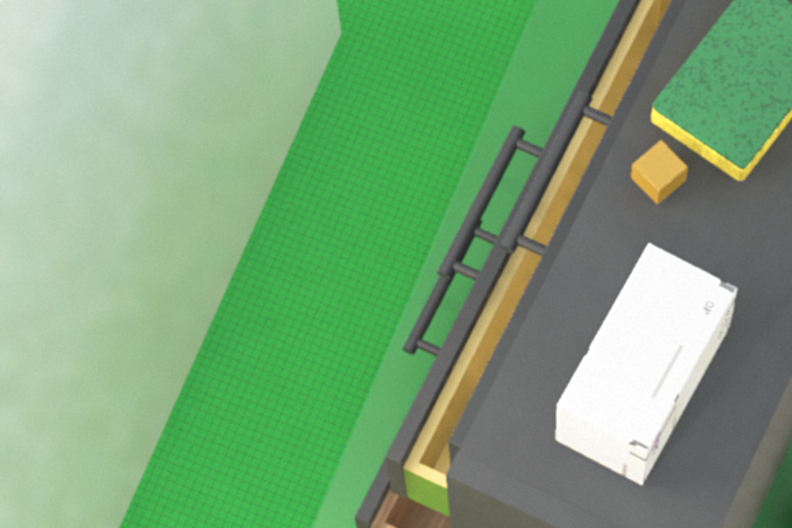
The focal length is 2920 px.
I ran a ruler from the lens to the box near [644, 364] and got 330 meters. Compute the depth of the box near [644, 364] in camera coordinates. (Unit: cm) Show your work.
330 meters can't be right, so I'll go by the picture.
Real size ≈ 7.1 cm
Endpoints: (596, 336), (693, 390)
Size in pixels = sqrt((693 - 596)^2 + (390 - 336)^2) = 111 px
Distance = focal length * real size / size in pixels = 2920 * 7.1 / 111 = 186.8 cm
